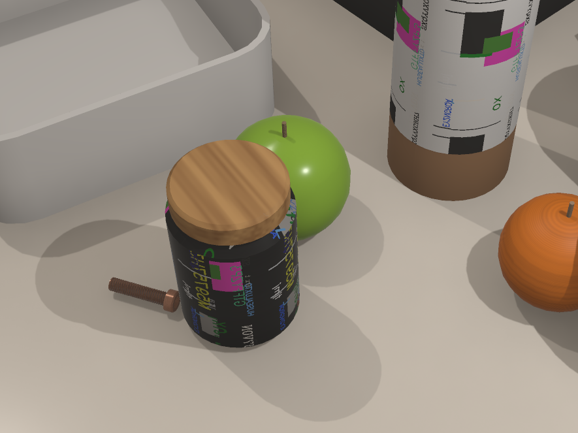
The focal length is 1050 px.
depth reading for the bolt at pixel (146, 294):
0.583 m
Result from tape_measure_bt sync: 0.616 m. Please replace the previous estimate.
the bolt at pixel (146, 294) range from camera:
0.616 m
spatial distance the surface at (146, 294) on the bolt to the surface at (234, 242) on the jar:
0.109 m
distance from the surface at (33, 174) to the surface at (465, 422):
0.295 m
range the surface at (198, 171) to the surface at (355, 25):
0.287 m
